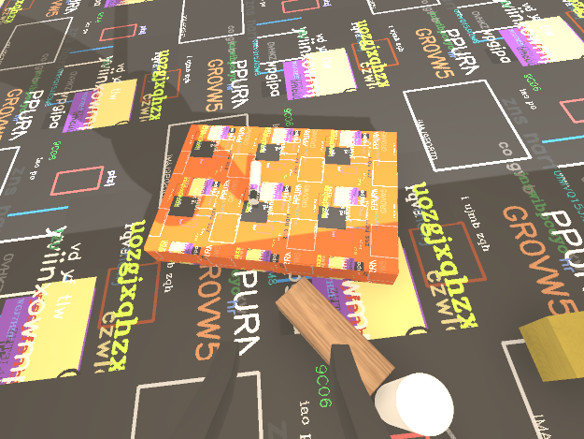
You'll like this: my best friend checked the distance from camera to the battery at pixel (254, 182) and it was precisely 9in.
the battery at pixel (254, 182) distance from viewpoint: 9in
